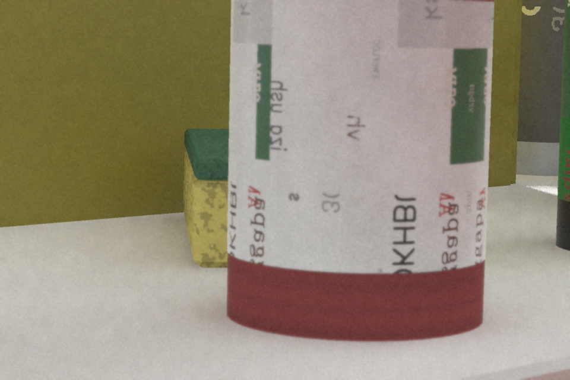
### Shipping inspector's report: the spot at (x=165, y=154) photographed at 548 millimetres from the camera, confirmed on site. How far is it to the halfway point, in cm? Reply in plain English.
Going by the figure you gave, it's 27.4 cm.

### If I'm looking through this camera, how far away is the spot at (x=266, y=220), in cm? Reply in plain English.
The depth of the spot at (x=266, y=220) is 34.7 cm.

